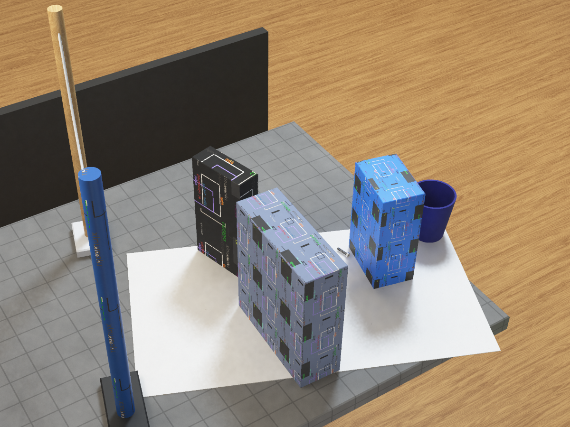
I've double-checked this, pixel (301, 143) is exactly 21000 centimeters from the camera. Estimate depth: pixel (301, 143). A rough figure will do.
21000 centimeters can't be right. It looks like about 167 centimeters.
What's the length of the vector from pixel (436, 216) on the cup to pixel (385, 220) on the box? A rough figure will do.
15 centimeters
